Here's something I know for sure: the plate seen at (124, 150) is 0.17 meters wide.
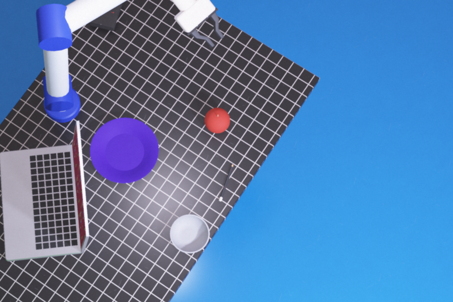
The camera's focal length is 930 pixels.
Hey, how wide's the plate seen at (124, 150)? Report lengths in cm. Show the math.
Real span ≈ 17.0 cm (from the question)
No estimate is needed, so the answer is 17.0 cm.
